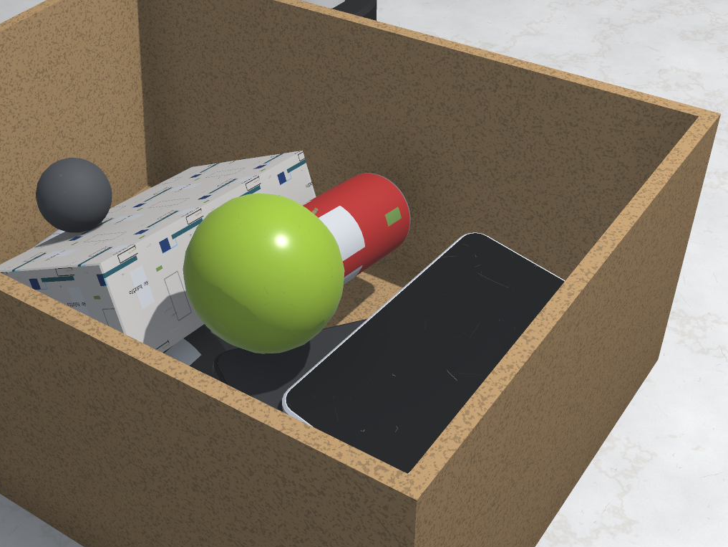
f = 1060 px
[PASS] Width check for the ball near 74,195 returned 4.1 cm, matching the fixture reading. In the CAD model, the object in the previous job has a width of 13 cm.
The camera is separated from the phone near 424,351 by 52.5 cm.
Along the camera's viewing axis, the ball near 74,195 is 57.9 cm out.
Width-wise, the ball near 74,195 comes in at 4.1 cm.
